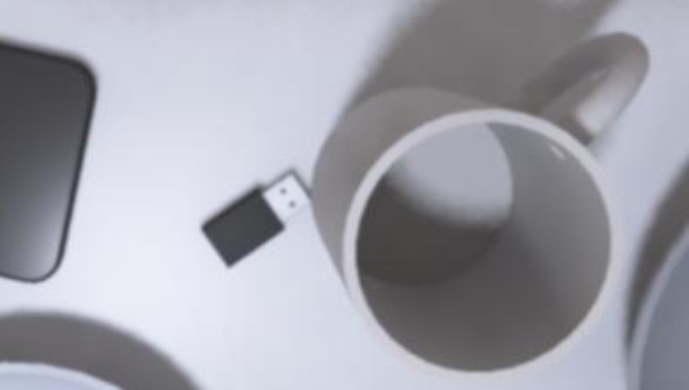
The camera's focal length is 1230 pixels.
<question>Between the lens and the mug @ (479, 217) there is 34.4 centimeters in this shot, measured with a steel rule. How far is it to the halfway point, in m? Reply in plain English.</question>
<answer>It works out to 0.172 meters.</answer>
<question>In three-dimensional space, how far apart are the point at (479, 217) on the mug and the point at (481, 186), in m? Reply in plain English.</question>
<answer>Straight line: 0.009 meters.</answer>
